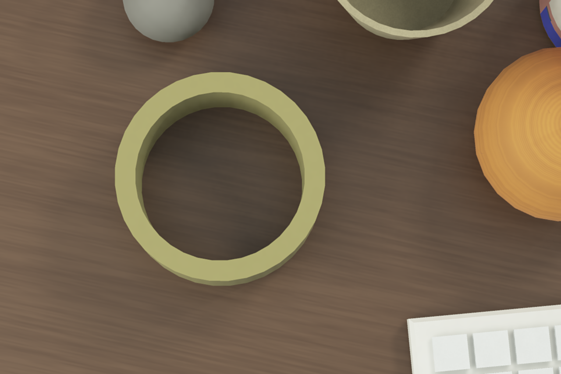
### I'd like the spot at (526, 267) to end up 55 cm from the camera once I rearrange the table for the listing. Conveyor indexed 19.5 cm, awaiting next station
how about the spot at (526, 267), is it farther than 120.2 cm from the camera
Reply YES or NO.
NO

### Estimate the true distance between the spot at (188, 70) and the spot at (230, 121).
~3.2 cm

